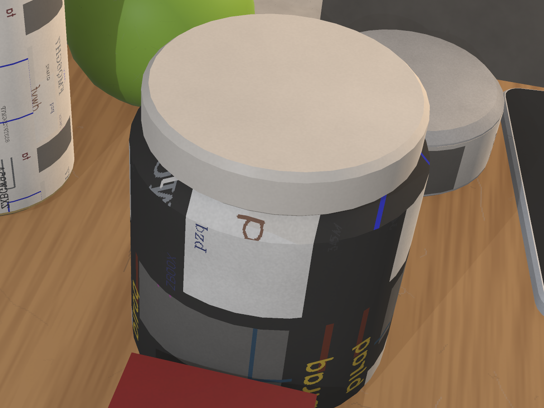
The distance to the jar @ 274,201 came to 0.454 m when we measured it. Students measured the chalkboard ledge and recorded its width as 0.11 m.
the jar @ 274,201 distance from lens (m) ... 0.454
